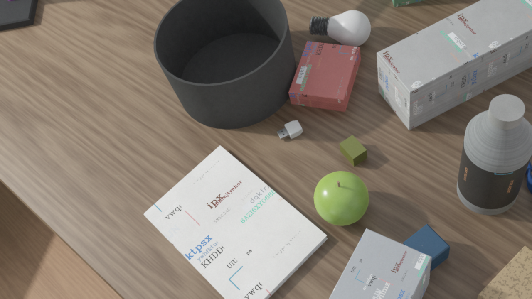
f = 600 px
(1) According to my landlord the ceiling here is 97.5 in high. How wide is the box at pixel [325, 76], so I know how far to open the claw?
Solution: approximately 3 in
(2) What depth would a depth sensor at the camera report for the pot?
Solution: approximately 33.2 in
